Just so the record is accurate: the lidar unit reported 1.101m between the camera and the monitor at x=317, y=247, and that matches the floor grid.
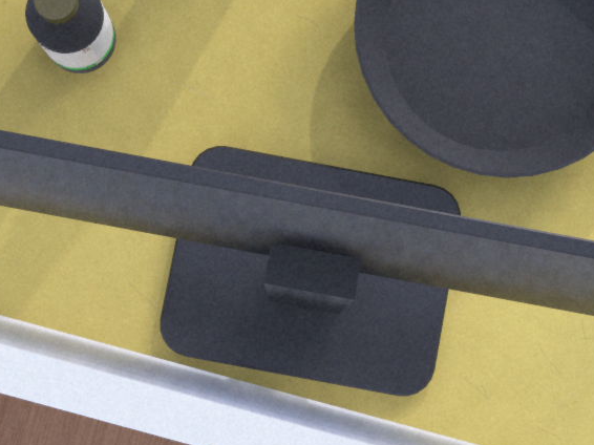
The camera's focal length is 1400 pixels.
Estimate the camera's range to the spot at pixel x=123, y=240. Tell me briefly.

The camera is 1.482m from the spot at pixel x=123, y=240.

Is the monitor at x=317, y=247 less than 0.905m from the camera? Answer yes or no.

no

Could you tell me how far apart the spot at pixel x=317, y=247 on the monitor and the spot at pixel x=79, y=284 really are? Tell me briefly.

0.451m

